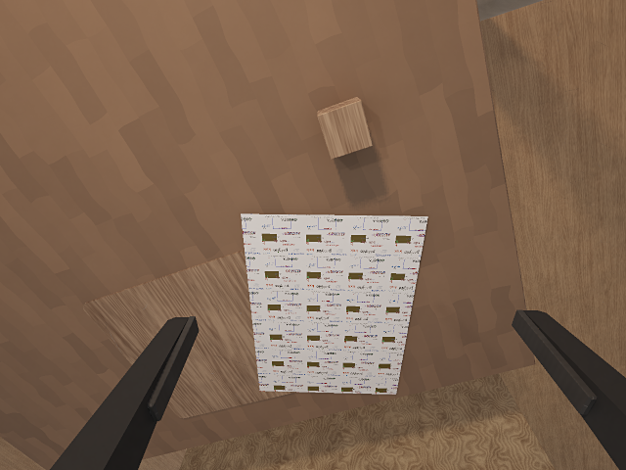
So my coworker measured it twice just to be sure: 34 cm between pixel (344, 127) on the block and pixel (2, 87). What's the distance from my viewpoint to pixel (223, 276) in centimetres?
The camera is 41 cm from pixel (223, 276).
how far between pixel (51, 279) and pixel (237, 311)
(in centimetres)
25 cm
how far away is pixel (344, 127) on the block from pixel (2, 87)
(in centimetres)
Based on your figure, 34 cm.
